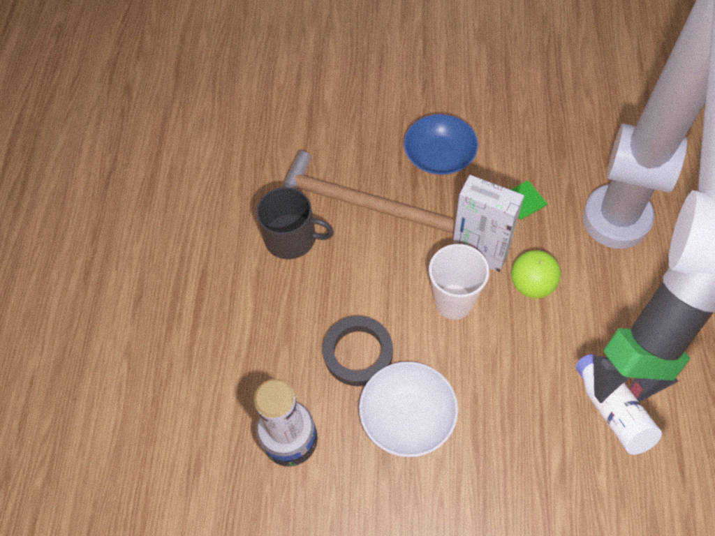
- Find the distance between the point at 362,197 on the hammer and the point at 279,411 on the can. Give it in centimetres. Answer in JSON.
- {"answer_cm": 48.6}
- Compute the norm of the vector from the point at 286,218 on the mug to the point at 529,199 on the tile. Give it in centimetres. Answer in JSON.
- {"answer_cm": 42.7}
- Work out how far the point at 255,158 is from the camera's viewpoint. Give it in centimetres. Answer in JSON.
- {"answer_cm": 147.2}
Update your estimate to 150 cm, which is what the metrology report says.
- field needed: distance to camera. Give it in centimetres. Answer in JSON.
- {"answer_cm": 150}
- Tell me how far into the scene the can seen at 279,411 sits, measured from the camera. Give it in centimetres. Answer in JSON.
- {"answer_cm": 105.4}
